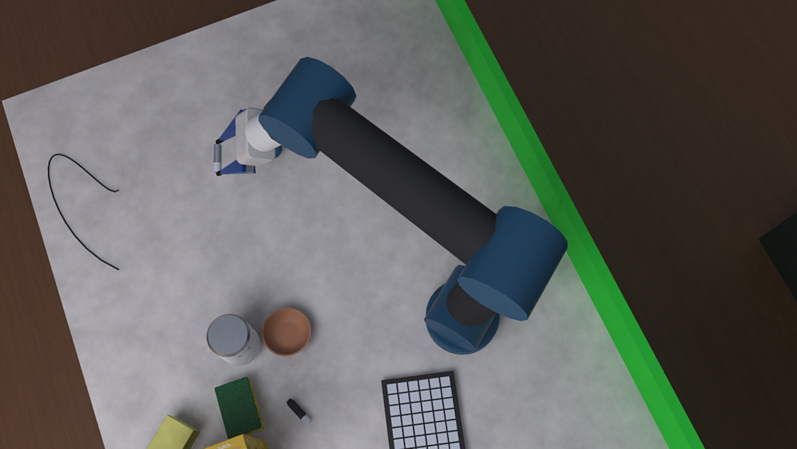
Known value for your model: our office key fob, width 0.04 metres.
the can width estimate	0.07 metres
